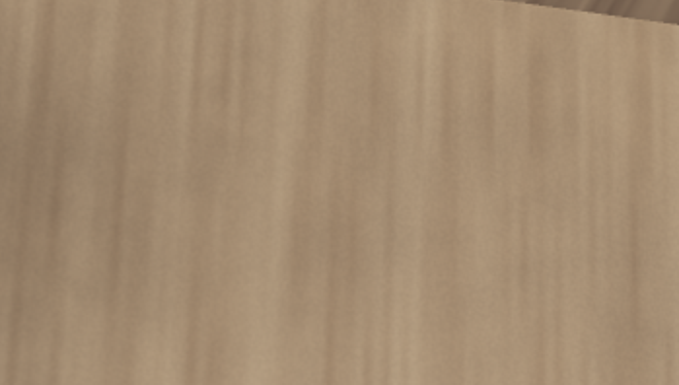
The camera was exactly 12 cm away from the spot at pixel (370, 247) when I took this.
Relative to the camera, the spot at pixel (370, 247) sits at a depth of 12 cm.
